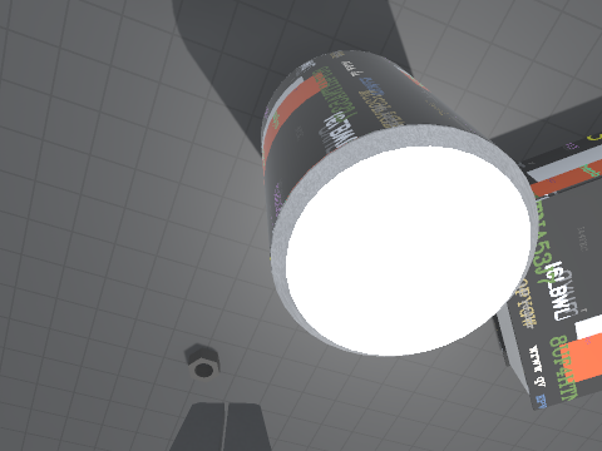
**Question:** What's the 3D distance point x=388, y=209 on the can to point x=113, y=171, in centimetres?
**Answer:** ~15.1 cm

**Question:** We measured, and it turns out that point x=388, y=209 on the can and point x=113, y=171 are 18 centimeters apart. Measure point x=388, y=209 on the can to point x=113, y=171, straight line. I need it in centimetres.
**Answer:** 18 cm

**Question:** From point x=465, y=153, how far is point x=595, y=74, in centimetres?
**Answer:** ~17.6 cm

